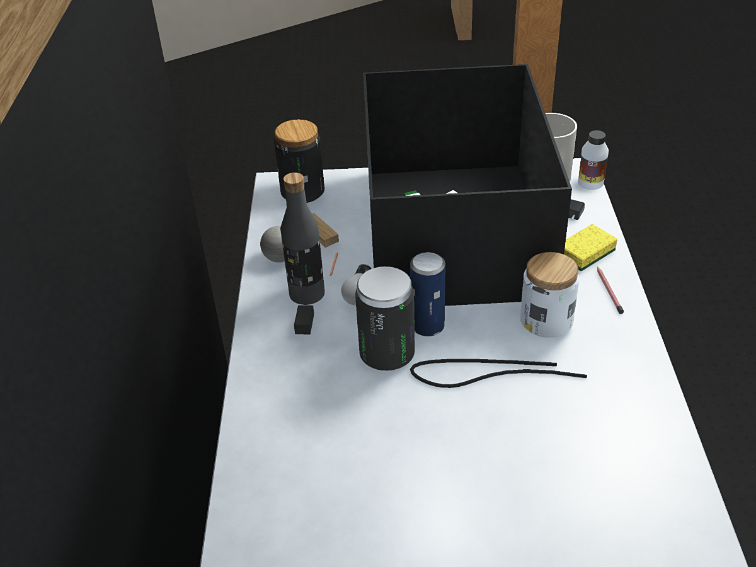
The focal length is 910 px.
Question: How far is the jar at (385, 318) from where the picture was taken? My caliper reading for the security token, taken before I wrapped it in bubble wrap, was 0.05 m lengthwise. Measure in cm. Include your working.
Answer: Physical span ≈ 15.7 cm
Opposite edges: (383, 266), (386, 370)
Span in pixels = √((386 - 383)² + (370 - 266)²) = 104 px
Distance = focal length × physical span / span in pixels = 910 × 15.7 / 104 = 137.4 cm
